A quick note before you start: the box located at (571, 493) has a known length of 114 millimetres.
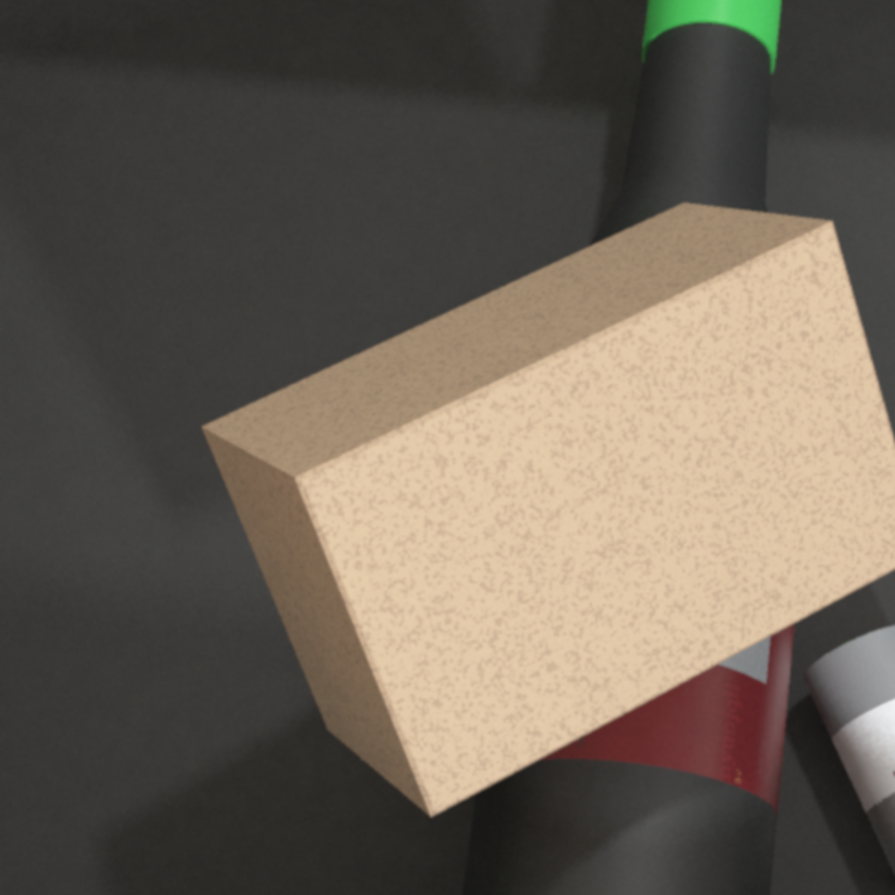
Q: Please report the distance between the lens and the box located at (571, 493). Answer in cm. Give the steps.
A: Physical size = 11.4 cm (as stated)
Edge pixels: (288, 634), (872, 363)
Size in pixels = √((872 - 288)² + (634 - 363)²) = 644 px
Focal length ≈ 2130 px
Distance = focal length × physical size / size in pixels = 2130 × 11.4 / 644 = 37.7 cm
